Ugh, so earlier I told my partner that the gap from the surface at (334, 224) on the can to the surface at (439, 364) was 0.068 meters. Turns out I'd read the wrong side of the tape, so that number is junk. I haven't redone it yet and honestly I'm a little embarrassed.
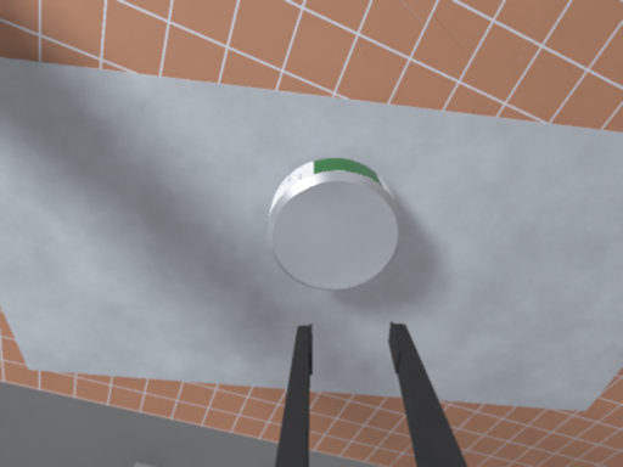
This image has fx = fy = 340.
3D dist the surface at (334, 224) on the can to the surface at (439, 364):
0.2 meters
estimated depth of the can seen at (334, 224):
0.202 meters
